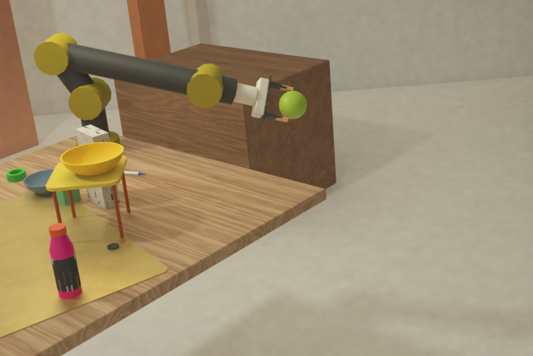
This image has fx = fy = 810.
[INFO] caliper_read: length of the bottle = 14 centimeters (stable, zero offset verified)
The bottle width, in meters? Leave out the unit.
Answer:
0.04
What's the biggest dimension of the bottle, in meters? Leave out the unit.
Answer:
0.14
